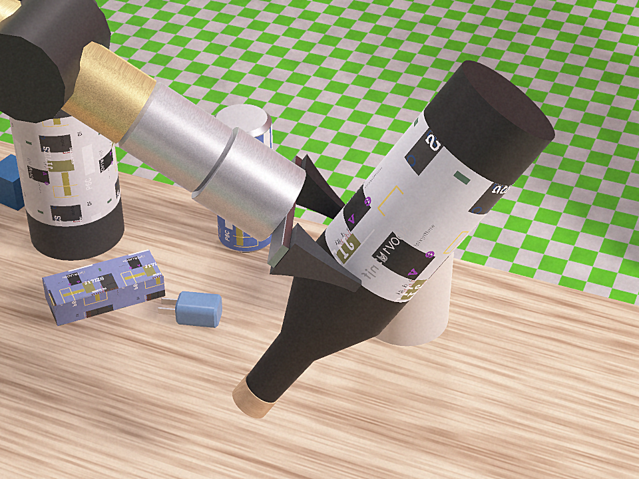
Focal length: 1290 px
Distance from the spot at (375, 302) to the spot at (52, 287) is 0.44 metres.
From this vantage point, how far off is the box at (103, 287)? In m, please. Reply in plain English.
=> The box at (103, 287) has a depth from the camera of 1.326 metres.
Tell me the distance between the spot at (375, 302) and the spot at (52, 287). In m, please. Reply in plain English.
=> Taking depth into account, the spot at (375, 302) and the spot at (52, 287) are 0.44 metres apart.
